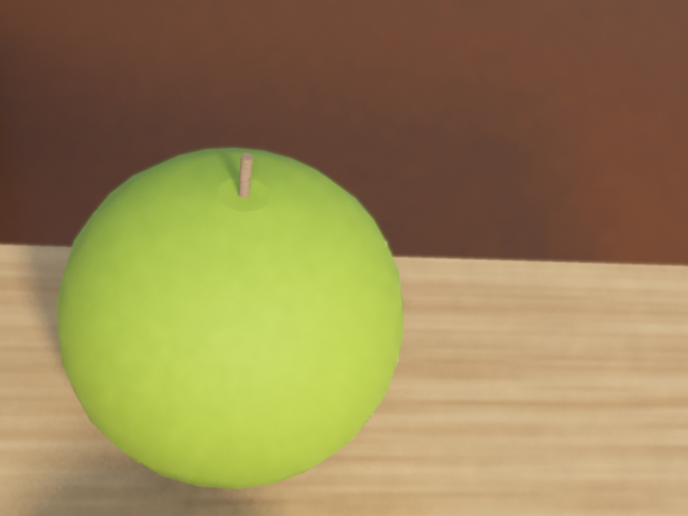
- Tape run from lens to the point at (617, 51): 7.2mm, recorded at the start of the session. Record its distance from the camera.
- 7.2mm can't be right. It looks like about 1957mm.
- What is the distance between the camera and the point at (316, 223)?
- 275mm
